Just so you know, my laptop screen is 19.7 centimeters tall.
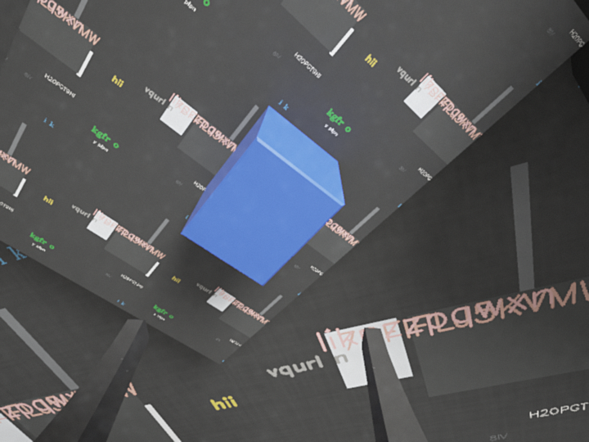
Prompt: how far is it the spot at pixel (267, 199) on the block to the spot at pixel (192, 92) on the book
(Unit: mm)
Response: 47

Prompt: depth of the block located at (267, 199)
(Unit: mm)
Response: 102

